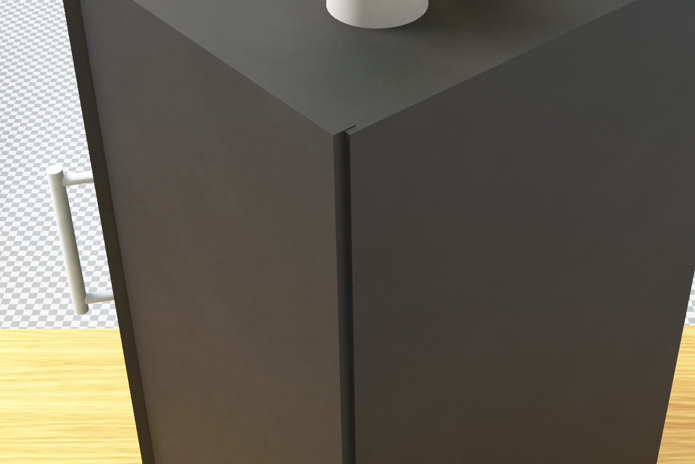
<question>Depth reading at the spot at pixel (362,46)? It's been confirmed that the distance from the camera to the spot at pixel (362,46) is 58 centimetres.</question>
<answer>58 centimetres</answer>
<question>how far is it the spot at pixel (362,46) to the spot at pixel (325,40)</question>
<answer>1.8 centimetres</answer>
